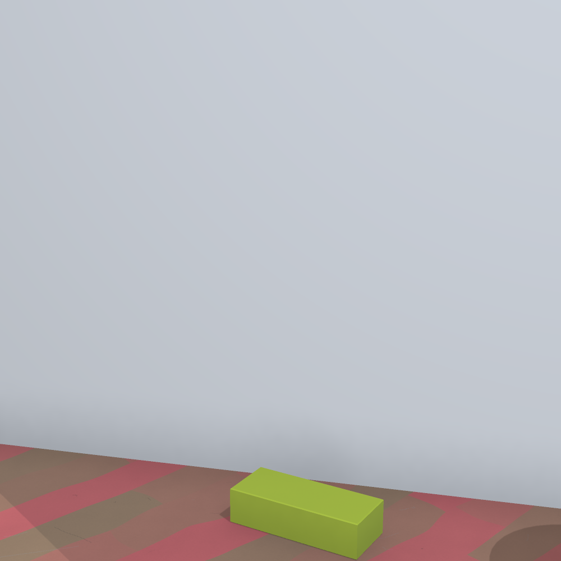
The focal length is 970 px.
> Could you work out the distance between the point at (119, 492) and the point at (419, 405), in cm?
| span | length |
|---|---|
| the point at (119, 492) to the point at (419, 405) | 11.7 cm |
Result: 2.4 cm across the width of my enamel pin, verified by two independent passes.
11.7 cm.
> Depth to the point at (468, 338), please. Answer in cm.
34.6 cm.
